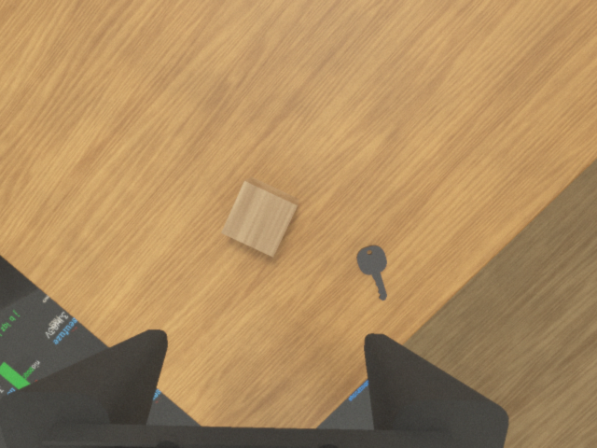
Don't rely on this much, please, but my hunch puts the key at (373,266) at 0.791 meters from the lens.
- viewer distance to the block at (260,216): 0.342 meters
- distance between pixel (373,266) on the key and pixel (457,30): 0.187 meters
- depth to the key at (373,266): 0.385 meters
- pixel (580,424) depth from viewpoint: 0.654 meters
